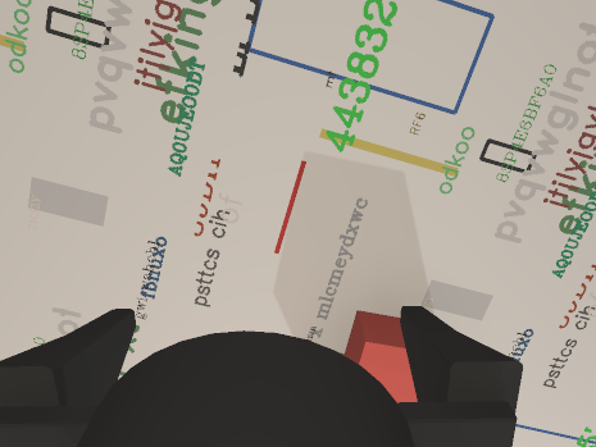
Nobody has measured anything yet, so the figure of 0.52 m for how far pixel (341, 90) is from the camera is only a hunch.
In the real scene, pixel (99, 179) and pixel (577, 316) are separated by 0.259 m, point to point.
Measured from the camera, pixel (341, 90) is 0.233 m away.
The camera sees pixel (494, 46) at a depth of 0.229 m.
